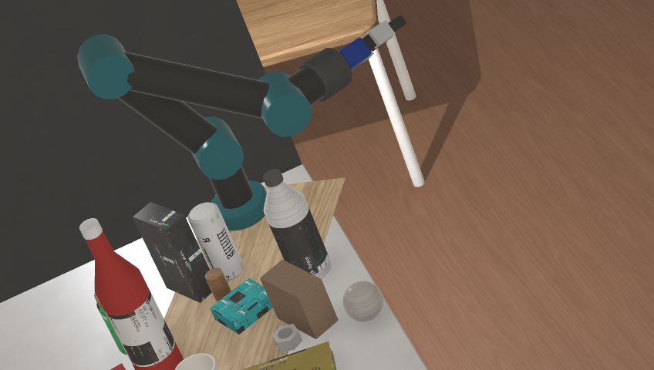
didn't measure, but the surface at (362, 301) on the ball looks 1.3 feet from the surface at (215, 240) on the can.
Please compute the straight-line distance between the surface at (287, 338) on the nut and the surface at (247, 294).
about 0.5 feet
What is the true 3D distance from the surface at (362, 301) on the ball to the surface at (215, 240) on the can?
about 1 foot
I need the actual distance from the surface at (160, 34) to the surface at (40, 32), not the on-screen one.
about 0.7 feet
